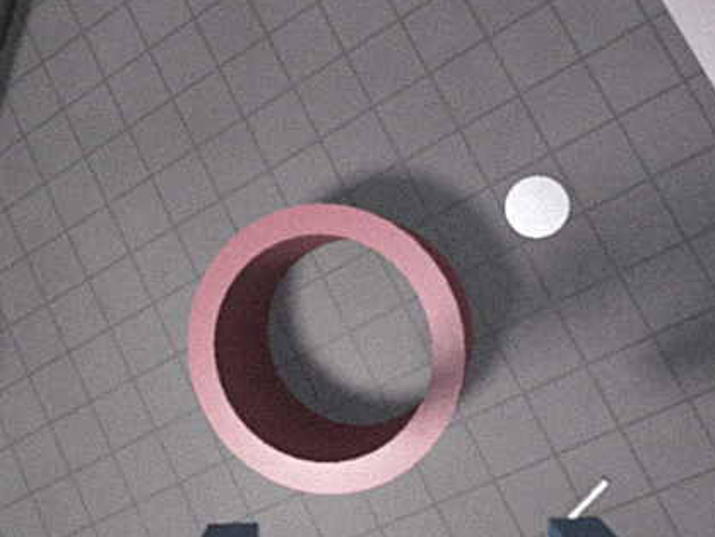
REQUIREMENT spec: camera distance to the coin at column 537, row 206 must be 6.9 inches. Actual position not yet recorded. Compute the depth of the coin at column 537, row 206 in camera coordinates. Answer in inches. 8.7
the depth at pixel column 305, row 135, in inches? 9.7
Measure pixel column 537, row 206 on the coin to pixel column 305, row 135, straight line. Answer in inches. 3.9
